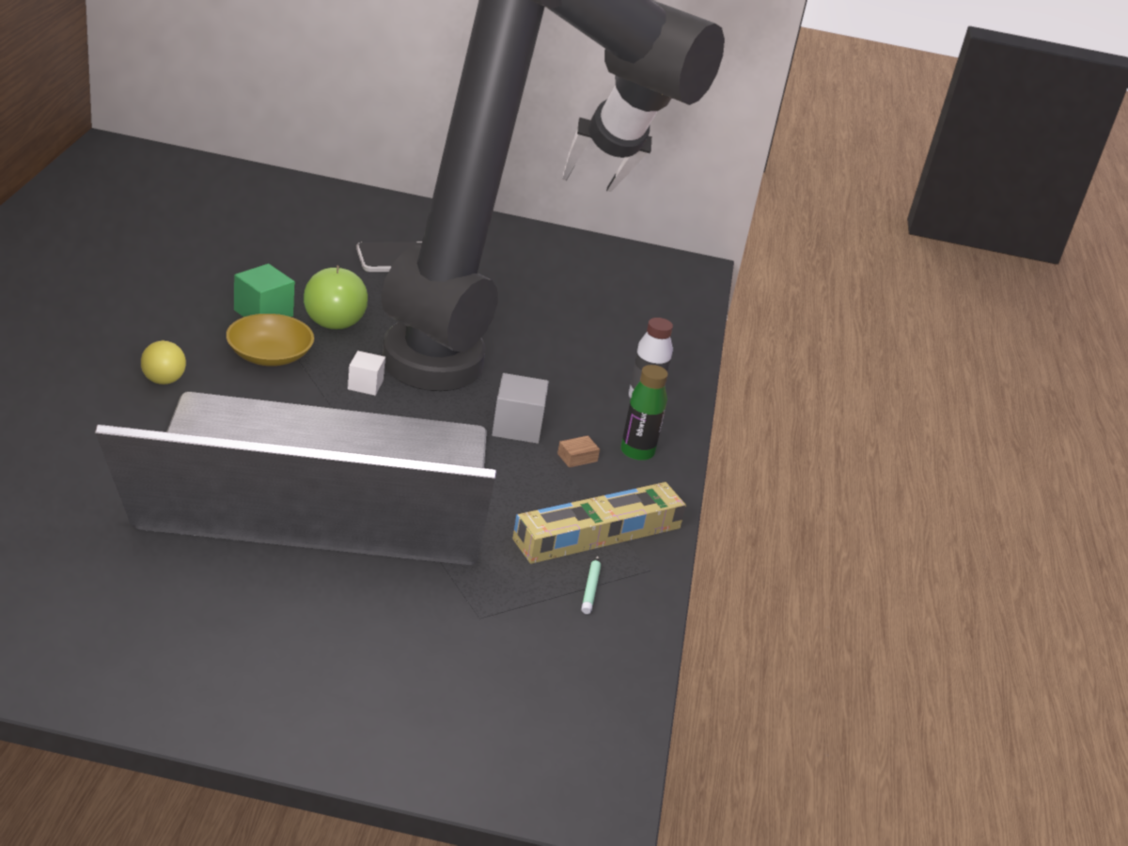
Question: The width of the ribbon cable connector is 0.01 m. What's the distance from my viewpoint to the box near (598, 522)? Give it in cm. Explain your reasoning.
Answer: True size ~ 5.2 cm
Edge pixels: (594, 498), (604, 545)
Size in pixels = sqrt((604 - 594)**2 + (545 - 498)**2) = 48 px
Focal length ~ 1410 px
Depth = focal length * true size / size in pixels = 1410 * 5.2 / 48 = 152.8 cm
